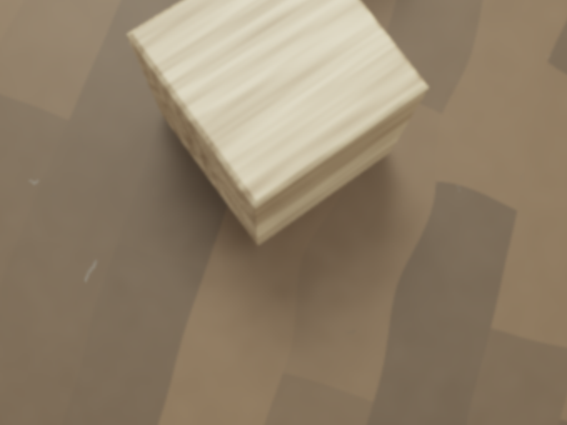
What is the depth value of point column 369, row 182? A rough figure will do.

8 in

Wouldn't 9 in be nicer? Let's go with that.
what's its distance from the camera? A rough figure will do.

8 in

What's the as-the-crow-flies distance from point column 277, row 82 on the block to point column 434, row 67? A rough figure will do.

3 in

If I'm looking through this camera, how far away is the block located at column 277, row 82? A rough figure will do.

6 in

